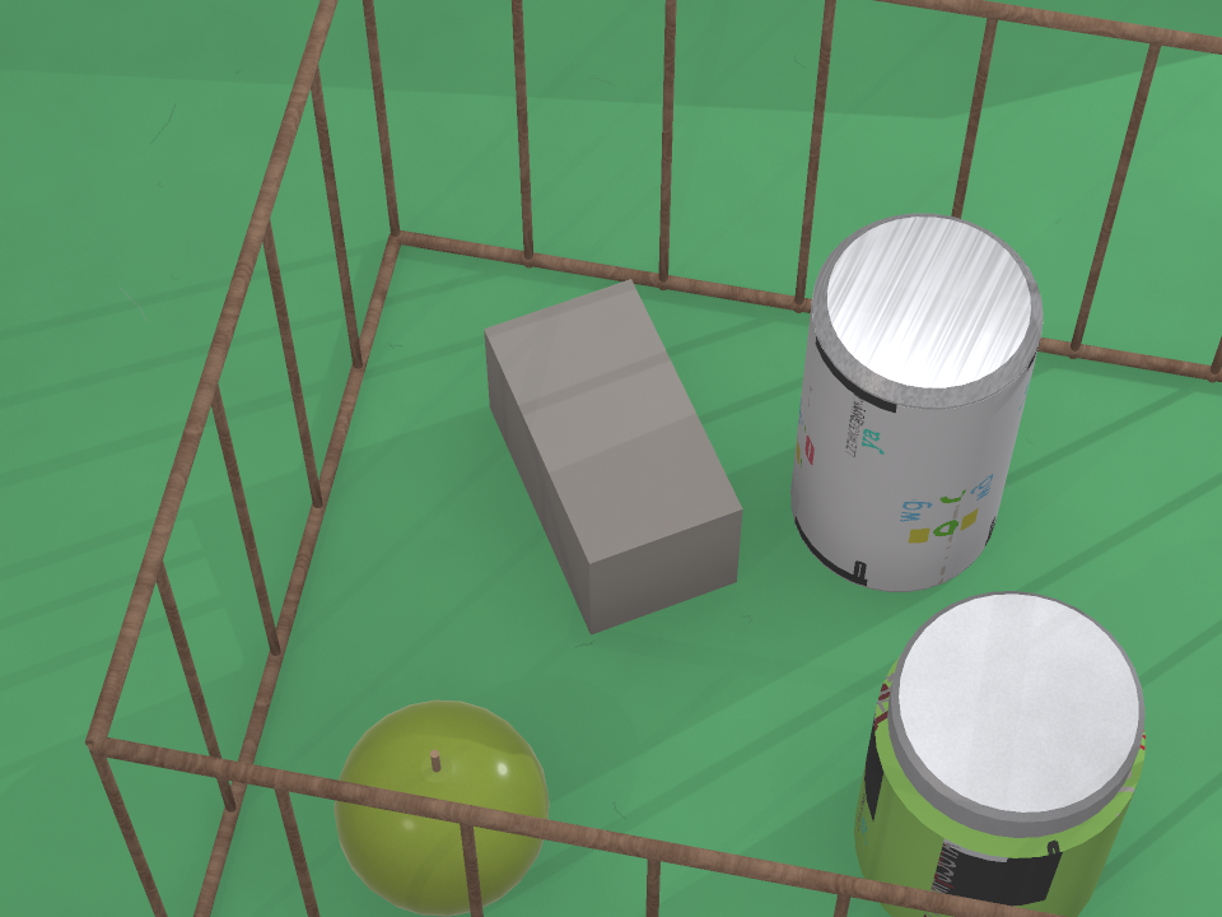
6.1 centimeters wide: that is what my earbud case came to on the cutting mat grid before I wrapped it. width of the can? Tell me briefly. I'd put it at 6.4 centimeters.
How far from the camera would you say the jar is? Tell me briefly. The jar sits about 76.2 centimeters away.
